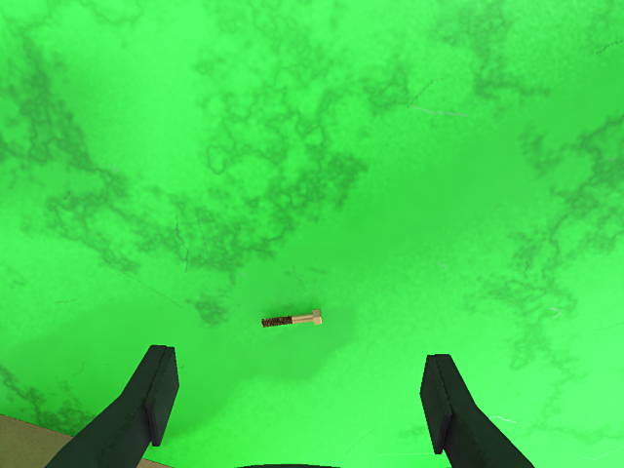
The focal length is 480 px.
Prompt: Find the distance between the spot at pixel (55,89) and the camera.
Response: 12.9 centimeters.

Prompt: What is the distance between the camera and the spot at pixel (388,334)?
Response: About 16.4 centimeters from the camera.

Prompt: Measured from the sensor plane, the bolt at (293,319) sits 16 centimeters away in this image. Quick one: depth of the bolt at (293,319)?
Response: The camera is 16 centimeters from the bolt at (293,319).

